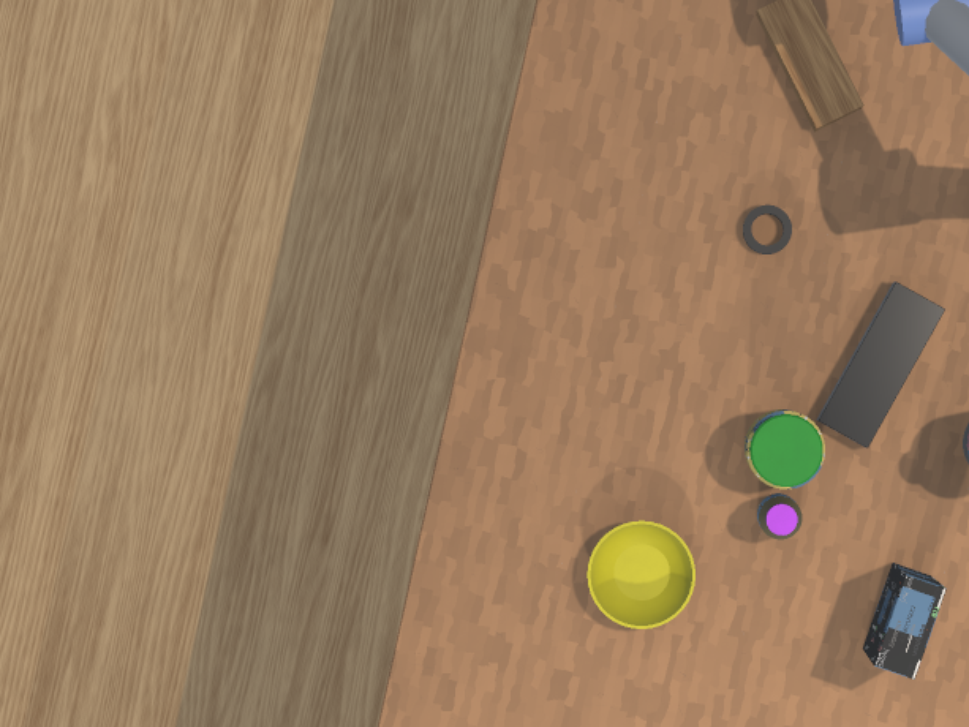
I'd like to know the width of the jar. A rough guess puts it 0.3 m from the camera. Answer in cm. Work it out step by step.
Distance ~ 264.8 cm
Opposite edges: (745, 449), (824, 449)
Apparent size = 824 - 745 = 79 px
Focal length ~ 2770 px
Actual size = distance * apparent size / focal length = 264.8 * 79 / 2770 = 7.6 cm
